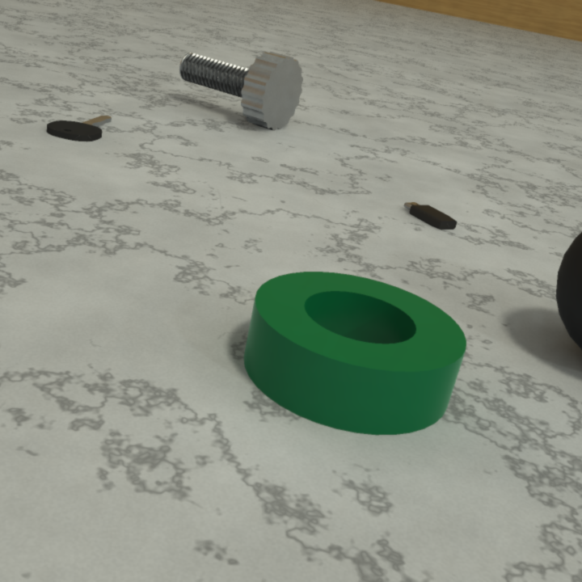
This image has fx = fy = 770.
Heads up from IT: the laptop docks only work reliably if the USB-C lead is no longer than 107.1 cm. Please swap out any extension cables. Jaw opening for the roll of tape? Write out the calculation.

Distance from the camera ≈ 20.7 cm
Edges: (249, 325), (455, 381)
Span in the image = sqrt((455 - 249)^2 + (381 - 325)^2) = 213 px
Actual span = distance from the camera * span in the image / focal length = 20.7 * 213 / 770 = 5.7 cm
